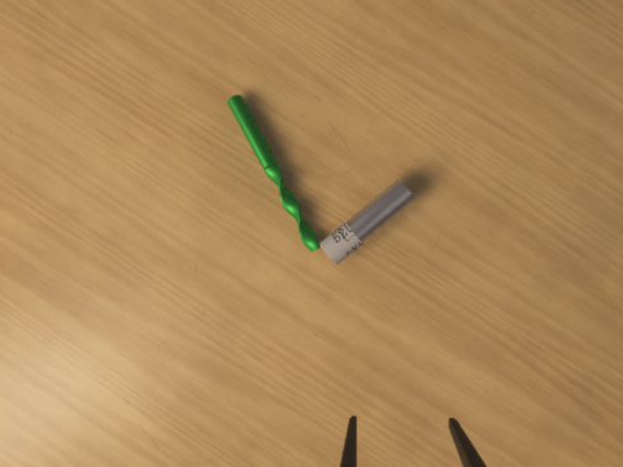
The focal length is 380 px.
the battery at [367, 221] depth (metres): 0.231
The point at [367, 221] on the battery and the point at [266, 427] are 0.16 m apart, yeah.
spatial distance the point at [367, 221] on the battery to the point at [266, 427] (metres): 0.16
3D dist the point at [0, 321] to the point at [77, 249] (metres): 0.077
